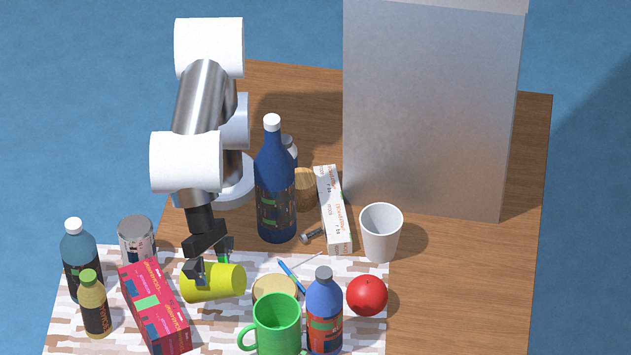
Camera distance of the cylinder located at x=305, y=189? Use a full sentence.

The cylinder located at x=305, y=189 has a depth from the camera of 2.7 m.

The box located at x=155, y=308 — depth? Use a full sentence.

The depth of the box located at x=155, y=308 is 2.51 m.

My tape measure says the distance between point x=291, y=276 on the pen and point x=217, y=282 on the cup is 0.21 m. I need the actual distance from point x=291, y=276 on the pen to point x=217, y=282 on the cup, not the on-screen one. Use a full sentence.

Measured in 3D, the distance from point x=291, y=276 on the pen to point x=217, y=282 on the cup is 0.21 m.

